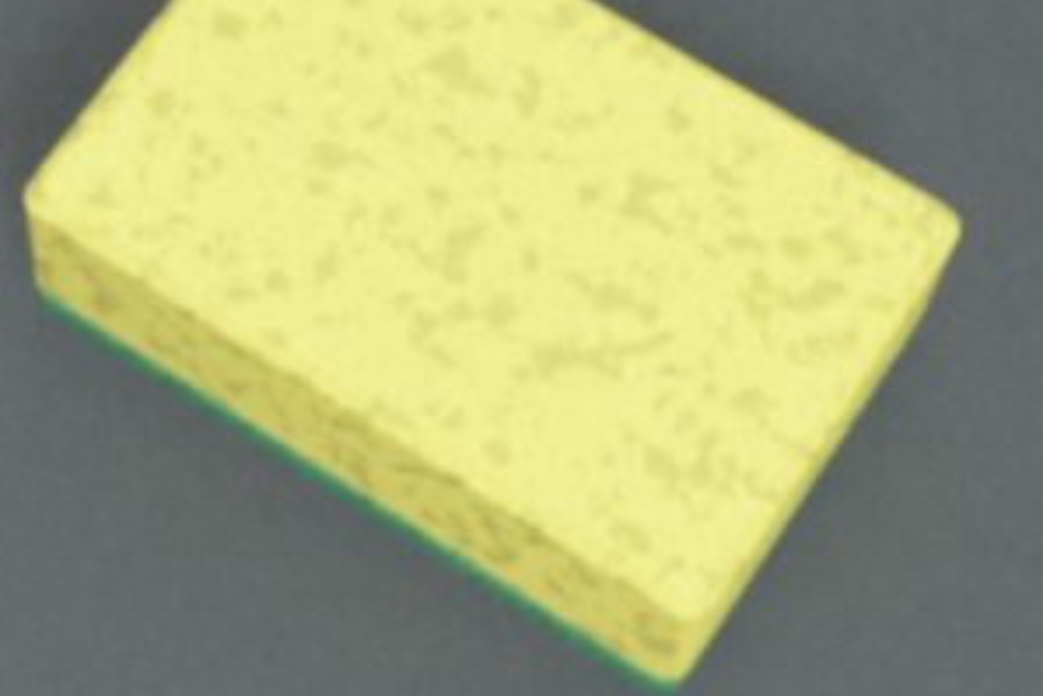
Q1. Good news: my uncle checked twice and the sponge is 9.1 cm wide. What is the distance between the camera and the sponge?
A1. The camera is 55.4 cm from the sponge.

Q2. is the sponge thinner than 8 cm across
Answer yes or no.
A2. No.

